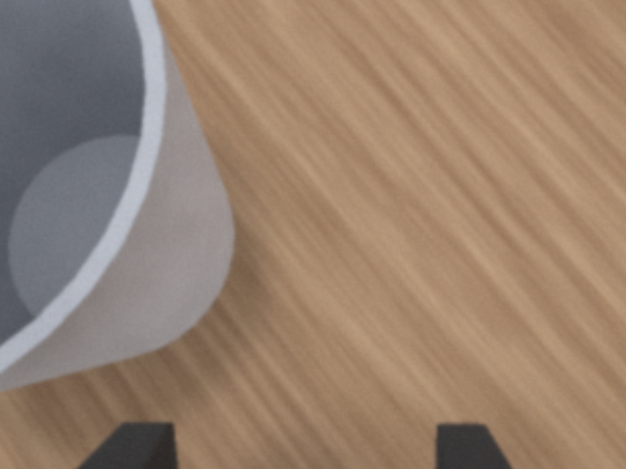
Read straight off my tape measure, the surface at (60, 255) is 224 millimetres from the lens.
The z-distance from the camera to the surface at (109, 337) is 148 millimetres.
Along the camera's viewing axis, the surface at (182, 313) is 190 millimetres out.
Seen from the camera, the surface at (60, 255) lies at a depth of 224 millimetres.
